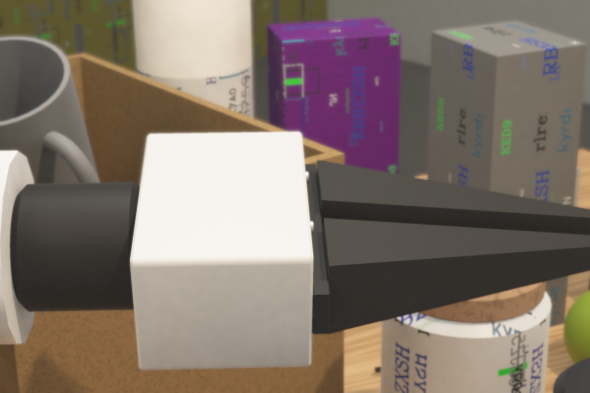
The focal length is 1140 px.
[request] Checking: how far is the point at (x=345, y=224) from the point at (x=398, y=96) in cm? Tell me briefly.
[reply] approx 50.2 centimetres
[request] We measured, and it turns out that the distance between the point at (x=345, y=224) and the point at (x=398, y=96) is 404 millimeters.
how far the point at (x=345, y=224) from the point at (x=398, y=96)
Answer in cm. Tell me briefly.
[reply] According to the information above, 40.4 centimetres.
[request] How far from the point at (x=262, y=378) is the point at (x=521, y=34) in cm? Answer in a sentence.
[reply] I get 23.4 centimetres.
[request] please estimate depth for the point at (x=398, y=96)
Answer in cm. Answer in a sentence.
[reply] The camera is 72.6 centimetres from the point at (x=398, y=96).
